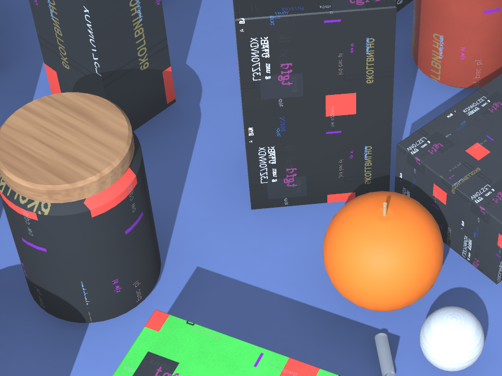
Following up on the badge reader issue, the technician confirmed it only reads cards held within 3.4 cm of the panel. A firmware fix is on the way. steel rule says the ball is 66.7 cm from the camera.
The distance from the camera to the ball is 66.7 cm.
